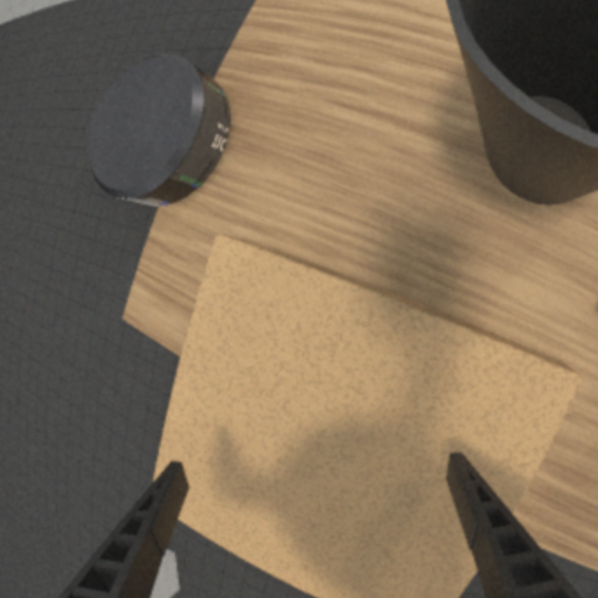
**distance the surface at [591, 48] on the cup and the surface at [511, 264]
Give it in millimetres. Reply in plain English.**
It comes to 101 mm.

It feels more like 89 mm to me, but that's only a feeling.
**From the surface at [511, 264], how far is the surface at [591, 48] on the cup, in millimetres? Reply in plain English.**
That's roughly 101 mm.

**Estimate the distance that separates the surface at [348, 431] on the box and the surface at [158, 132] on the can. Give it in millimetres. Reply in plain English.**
Approximately 171 mm.

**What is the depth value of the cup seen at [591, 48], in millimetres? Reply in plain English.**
Depth: 116 mm.

